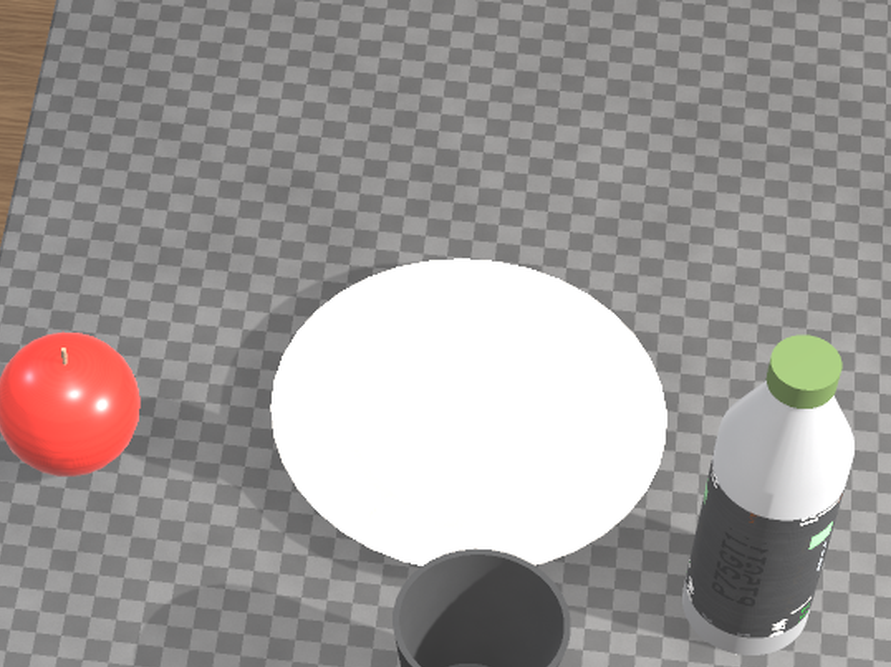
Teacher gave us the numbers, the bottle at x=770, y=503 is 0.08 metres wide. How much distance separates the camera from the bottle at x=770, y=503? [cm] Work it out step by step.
Real span = 8.0 cm, as given
Opposite edges: (709, 476), (837, 512)
Span in the image = sqrt((837 - 709)^2 + (512 - 476)^2) = 133 px
Focal length: about 3080 px
Depth = focal length * real span / span in the image = 3080 * 8.0 / 133 = 185.3 cm
